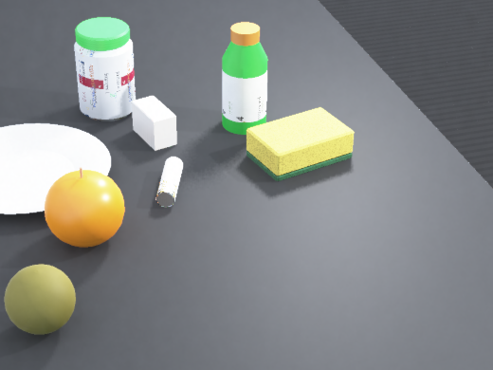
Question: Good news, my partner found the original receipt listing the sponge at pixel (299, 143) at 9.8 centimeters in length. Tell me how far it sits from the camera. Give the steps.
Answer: Physical size = 9.8 cm (from the question)
Endpoints: (250, 158), (349, 129)
Size in the image = √((349 - 250)² + (158 - 129)²) = 103 px
Focal length ≈ 1020 px
Distance from the camera = focal length × physical size / size in the image = 1020 × 9.8 / 103 = 97.0 cm
